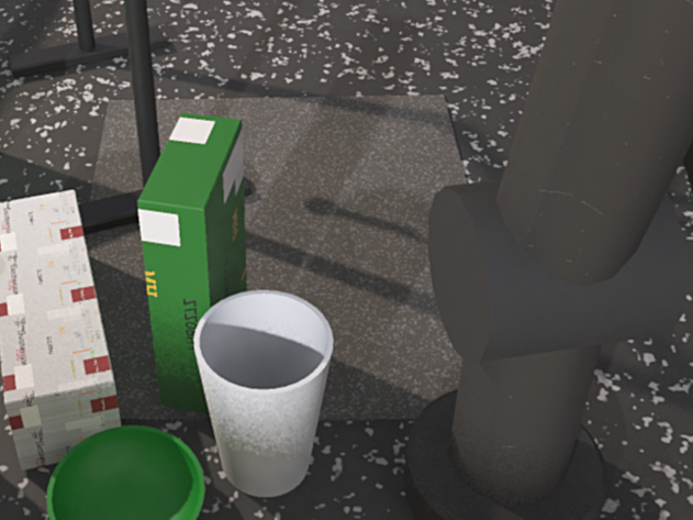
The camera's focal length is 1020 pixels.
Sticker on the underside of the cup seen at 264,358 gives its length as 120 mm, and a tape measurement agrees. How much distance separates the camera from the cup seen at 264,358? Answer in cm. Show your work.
Physical size ≈ 12.0 cm, as given
Opposite edges: (251, 291), (297, 485)
Size in the image = √((297 − 251)² + (485 − 291)²) = 199 px
Depth = focal length × physical size / size in the image = 1020 × 12.0 / 199 = 61.5 cm
